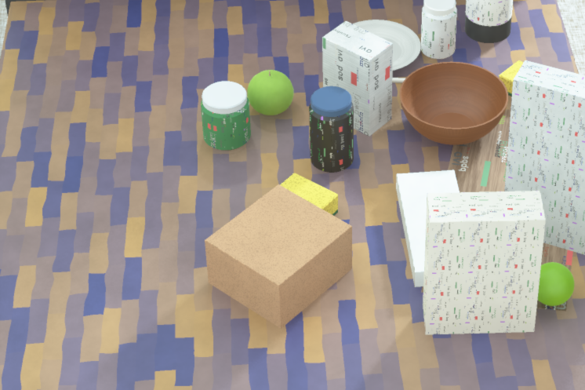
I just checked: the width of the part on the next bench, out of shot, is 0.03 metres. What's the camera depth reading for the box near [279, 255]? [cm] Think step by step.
Actual span ~ 19.7 cm
Edge pixels: (229, 295), (327, 213)
Span in the image = sqrt((327 - 229)**2 + (295 - 213)**2) = 128 px
Focal length ~ 1540 px
Distance from the camera = focal length * actual span / span in the image = 1540 * 19.7 / 128 = 237.0 cm
